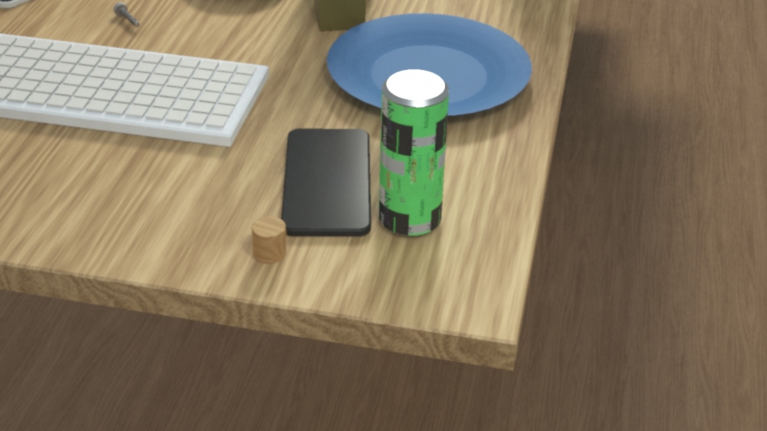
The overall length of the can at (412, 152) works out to 140 mm.
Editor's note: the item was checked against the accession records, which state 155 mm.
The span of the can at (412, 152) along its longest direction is 155 mm.
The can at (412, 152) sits 1102 mm from the camera.
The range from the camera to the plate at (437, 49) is 1449 mm.
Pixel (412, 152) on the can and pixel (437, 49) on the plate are 363 mm apart.
